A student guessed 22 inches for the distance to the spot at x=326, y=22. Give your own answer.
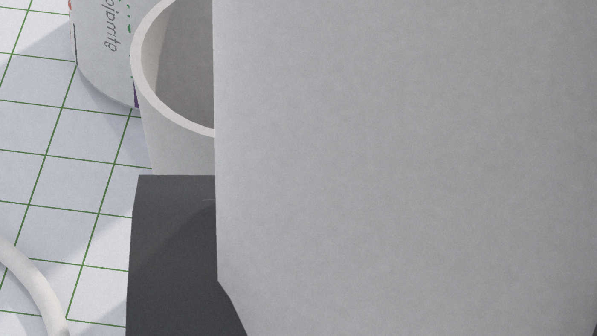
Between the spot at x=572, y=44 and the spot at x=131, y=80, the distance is 14.2 inches.
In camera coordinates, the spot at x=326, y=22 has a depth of 17.5 inches.
